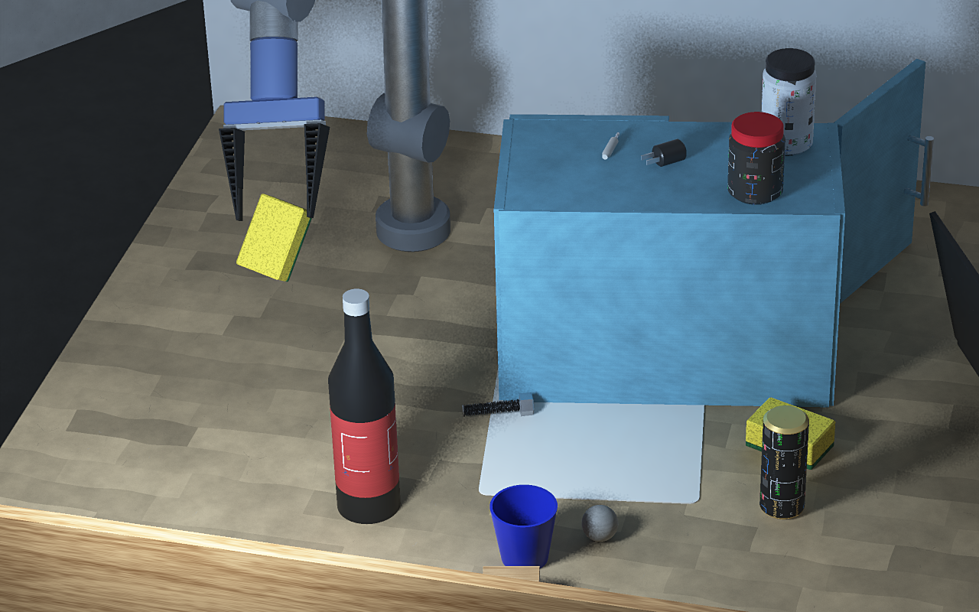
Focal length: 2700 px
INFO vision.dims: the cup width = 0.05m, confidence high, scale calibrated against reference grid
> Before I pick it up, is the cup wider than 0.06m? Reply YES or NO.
NO
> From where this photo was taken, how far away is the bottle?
2.28m
